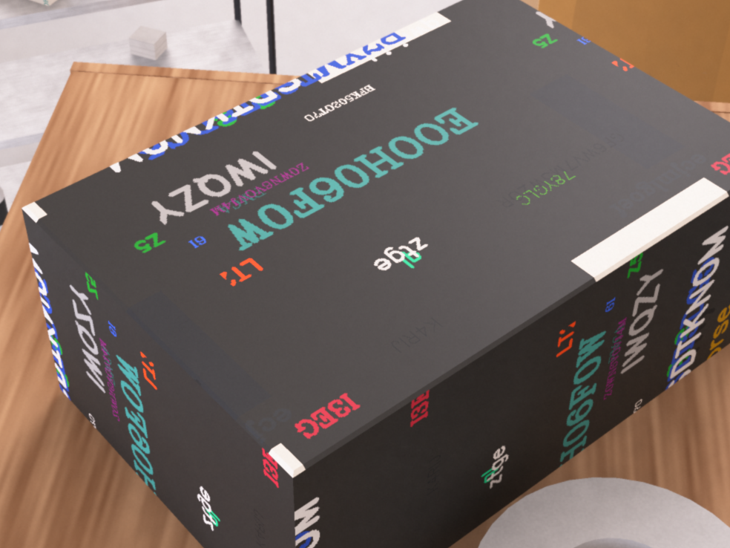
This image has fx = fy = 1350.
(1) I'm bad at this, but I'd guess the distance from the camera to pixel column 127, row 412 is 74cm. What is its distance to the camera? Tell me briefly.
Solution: Pixel column 127, row 412 is at a depth of 32.5cm.
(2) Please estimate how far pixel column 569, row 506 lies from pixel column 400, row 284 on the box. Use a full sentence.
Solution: The 3D distance between pixel column 400, row 284 on the box and pixel column 569, row 506 comes to 6.6cm.
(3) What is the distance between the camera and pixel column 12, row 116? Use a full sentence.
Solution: The range from the camera to pixel column 12, row 116 is 203.3cm.
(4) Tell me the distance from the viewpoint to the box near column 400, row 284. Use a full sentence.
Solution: The distance from the camera to the box near column 400, row 284 is 30cm.
